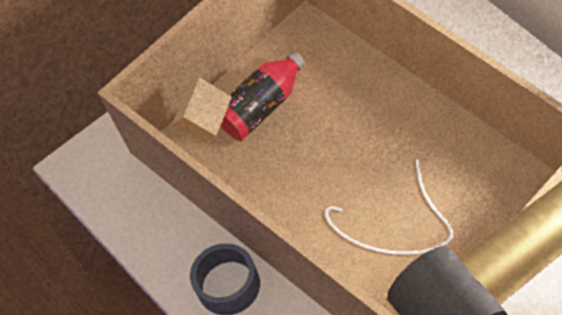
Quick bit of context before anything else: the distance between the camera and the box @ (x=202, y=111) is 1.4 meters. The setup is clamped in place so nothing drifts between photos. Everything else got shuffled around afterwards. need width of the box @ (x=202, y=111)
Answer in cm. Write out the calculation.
Depth ≈ 140.0 cm, as given
Opposite edges: (181, 101), (221, 118)
Span in pixels = sqrt((221 - 181)^2 + (118 - 101)^2) = 43 px
Focal length ≈ 1140 px
Physical span = depth * span in pixels / focal length = 140.0 * 43 / 1140 = 5.3 cm
